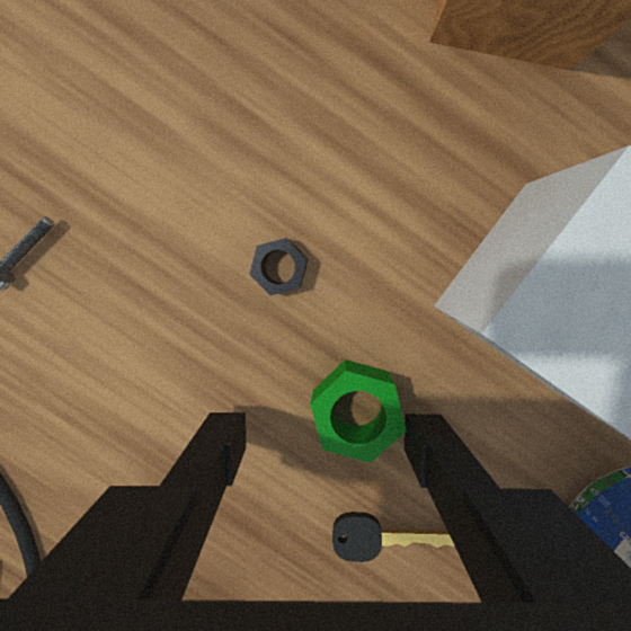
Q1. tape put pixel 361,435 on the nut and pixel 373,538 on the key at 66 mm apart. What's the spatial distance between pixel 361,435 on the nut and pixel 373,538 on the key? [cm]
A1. 6.6 cm

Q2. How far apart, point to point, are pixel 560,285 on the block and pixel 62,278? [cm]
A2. 23.9 cm

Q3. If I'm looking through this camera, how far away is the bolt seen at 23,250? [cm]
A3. 21.7 cm

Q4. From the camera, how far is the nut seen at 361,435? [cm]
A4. 21.8 cm

